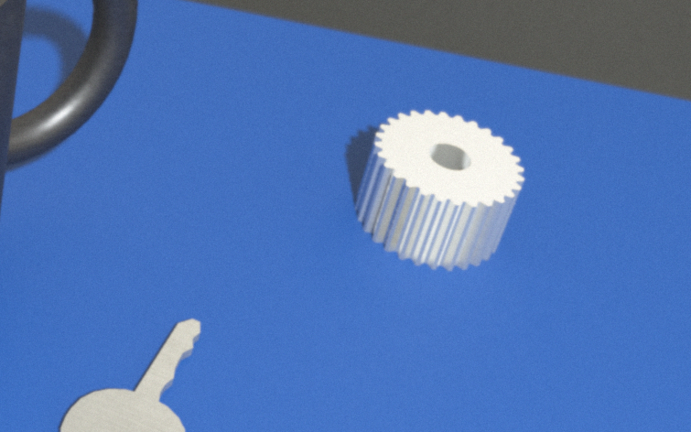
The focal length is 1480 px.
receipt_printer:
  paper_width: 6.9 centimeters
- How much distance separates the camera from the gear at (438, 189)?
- About 35.5 centimeters
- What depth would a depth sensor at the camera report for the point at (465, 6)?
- About 94.4 centimeters
